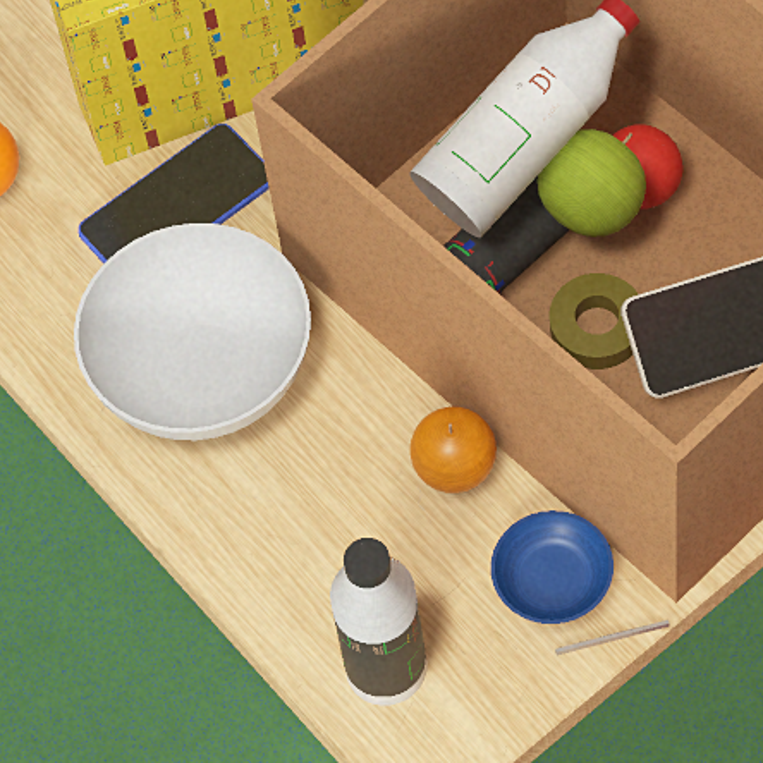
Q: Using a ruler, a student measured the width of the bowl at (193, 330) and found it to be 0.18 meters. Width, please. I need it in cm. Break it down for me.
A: Physical size = 18.0 cm (from the question)
Answer: 18.0 cm
